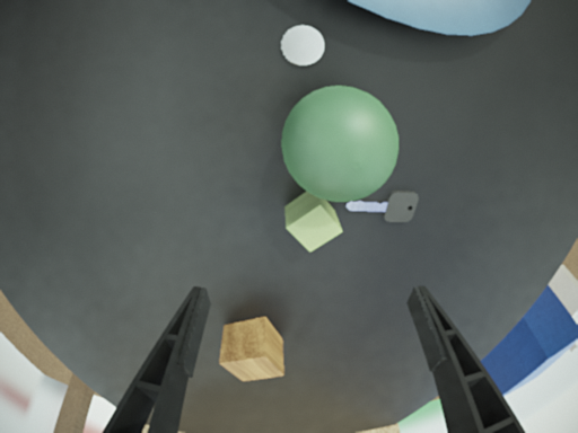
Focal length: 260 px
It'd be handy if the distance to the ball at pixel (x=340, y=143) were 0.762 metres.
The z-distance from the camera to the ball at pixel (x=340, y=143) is 0.094 metres.
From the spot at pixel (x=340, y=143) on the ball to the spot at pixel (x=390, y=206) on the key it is 0.094 metres.
